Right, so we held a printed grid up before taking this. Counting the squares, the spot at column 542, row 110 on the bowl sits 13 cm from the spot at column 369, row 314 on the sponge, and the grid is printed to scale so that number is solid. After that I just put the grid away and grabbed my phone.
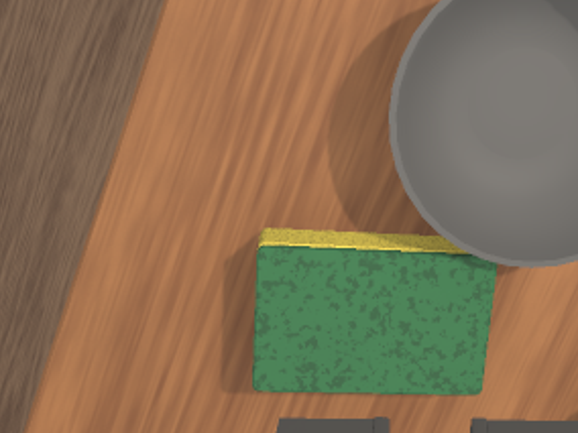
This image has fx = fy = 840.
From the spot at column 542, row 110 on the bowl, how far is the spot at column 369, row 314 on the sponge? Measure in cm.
13 cm

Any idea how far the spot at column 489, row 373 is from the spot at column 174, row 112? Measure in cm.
21.1 cm

